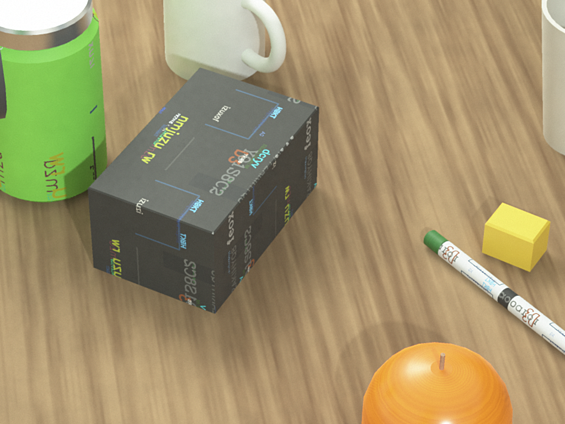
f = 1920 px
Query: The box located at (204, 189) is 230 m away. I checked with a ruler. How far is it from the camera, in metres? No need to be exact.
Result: I think there's been a mix-up: it looks like 1.1 m, not 230 m.
